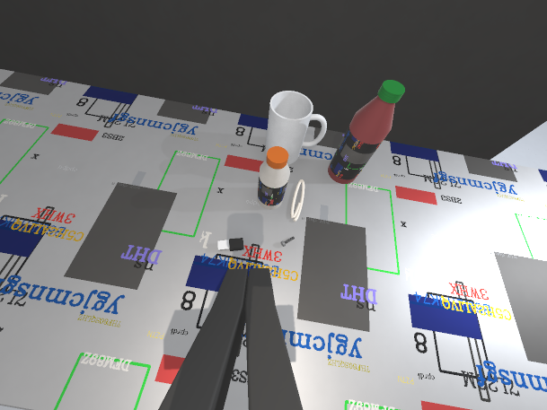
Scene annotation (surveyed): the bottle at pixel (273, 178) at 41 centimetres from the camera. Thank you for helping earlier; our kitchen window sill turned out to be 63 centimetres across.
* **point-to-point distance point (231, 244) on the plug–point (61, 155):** 45 centimetres
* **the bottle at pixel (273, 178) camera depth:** 41 centimetres
